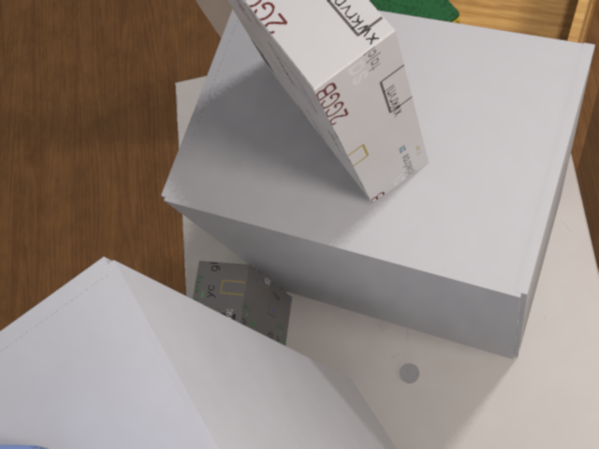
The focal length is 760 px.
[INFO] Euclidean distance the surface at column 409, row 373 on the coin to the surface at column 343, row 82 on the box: 0.594 meters
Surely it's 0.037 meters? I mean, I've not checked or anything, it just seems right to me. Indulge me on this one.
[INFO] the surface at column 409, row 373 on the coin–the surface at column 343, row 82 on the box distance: 0.594 meters
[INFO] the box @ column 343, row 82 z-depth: 0.432 meters
